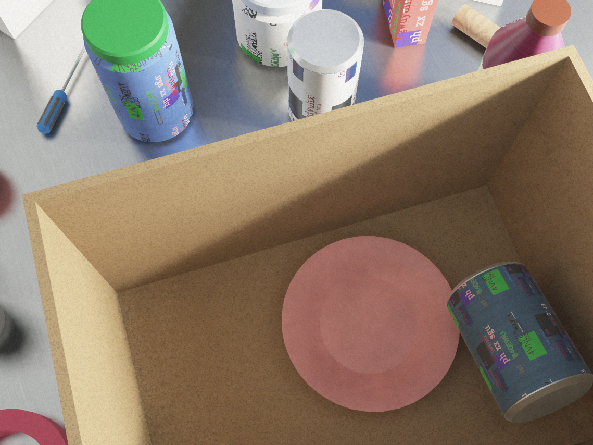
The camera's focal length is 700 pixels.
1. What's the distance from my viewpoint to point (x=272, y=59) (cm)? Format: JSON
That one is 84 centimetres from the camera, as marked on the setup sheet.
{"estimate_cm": 84}
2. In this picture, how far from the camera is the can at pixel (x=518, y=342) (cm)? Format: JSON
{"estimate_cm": 62.2}
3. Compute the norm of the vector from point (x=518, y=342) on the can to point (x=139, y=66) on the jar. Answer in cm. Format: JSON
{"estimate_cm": 44}
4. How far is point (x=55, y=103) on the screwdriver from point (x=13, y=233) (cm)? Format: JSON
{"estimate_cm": 16.1}
